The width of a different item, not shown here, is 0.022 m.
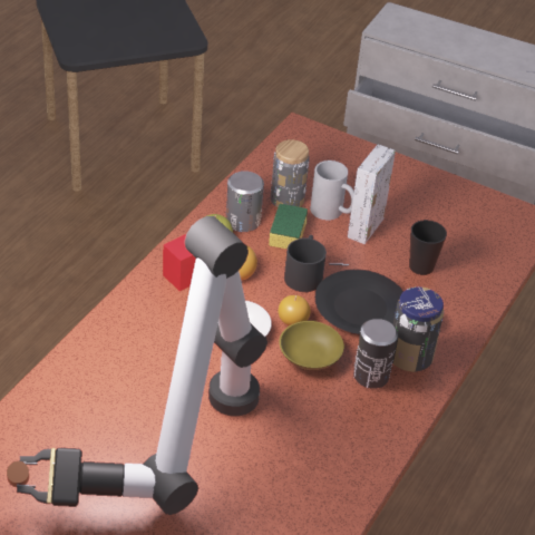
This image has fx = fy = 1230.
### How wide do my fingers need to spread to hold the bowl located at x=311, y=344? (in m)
0.1 m

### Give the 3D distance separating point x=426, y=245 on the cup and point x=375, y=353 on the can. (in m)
0.3 m

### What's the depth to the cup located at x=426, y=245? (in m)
2.4 m

